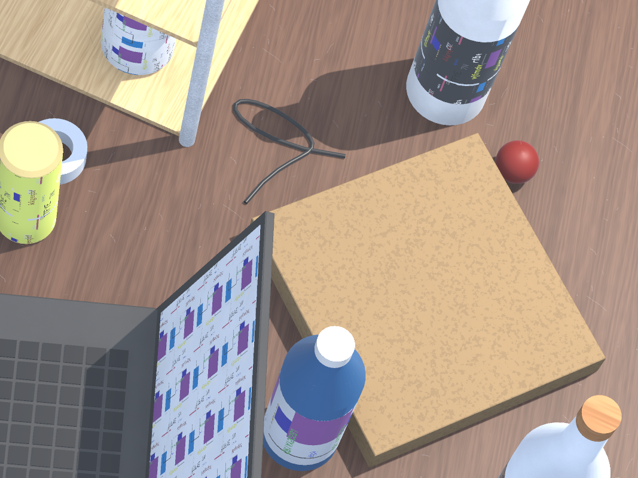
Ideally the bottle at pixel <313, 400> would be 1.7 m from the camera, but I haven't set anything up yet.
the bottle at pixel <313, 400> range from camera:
1.77 m
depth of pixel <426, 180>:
2.01 m
